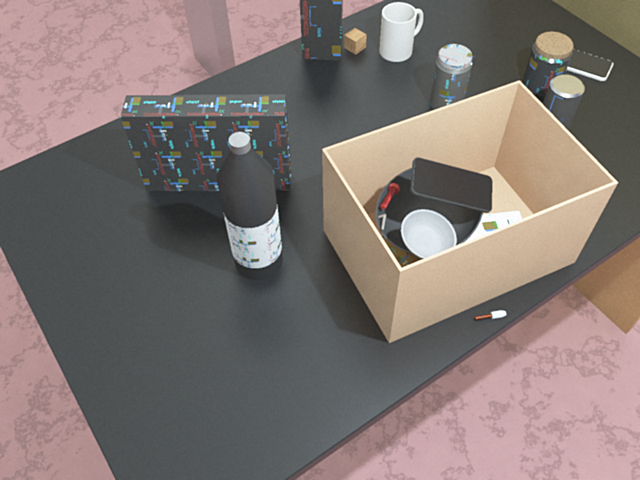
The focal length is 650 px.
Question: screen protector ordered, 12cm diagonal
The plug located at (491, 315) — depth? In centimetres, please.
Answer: 111.2

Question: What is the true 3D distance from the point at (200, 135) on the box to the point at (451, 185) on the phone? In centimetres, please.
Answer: 45.3

